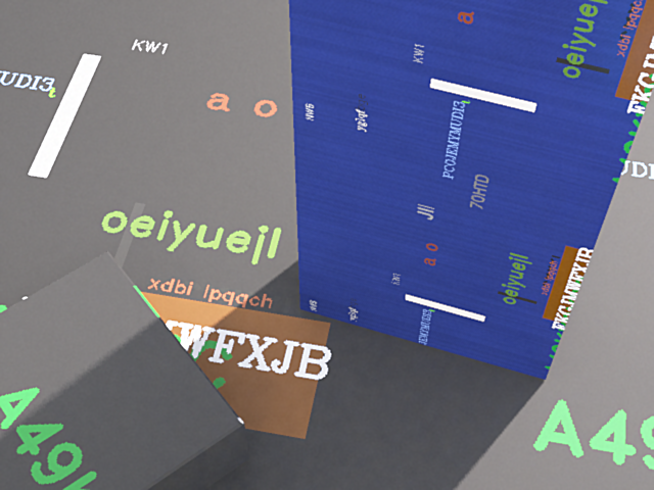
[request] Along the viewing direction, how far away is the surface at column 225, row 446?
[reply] Roughly 32 cm from the viewpoint.
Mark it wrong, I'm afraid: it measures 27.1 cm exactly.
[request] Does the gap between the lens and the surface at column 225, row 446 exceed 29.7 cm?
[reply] nope
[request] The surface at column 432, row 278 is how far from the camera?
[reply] That's 27.9 cm.
